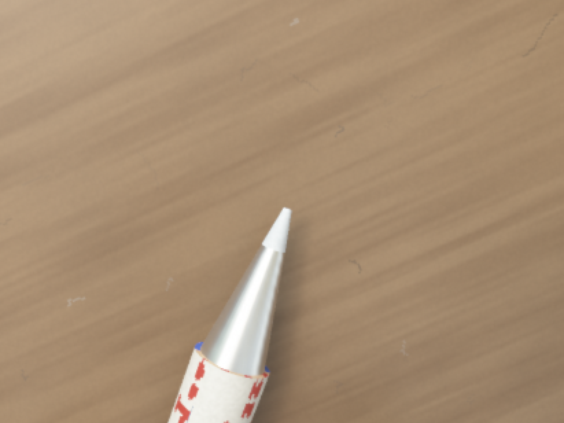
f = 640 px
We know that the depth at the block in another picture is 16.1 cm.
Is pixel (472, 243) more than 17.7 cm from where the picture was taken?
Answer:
No
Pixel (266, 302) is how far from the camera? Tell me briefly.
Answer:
Pixel (266, 302) is at a depth of 10.4 cm.
